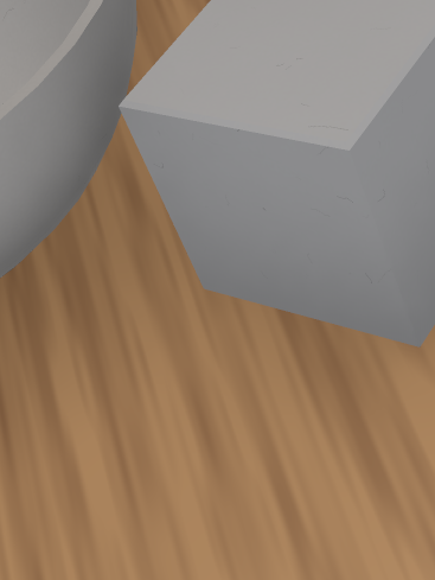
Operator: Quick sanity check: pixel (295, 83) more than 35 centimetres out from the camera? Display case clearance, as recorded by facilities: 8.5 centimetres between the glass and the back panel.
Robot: no
